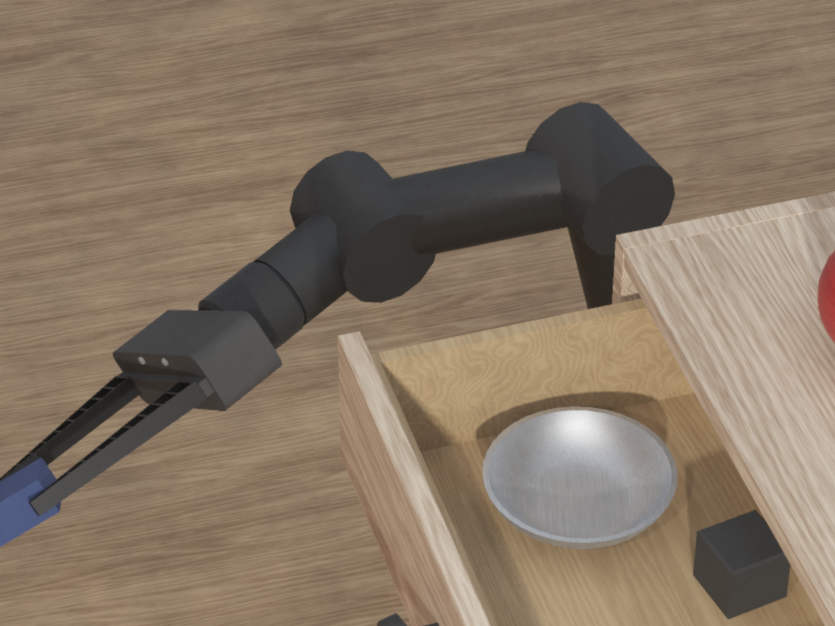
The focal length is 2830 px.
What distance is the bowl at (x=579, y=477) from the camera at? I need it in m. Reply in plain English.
Its depth is about 1.5 m.
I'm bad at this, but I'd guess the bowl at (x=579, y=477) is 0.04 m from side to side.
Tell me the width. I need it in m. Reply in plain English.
It's about 0.1 m across.
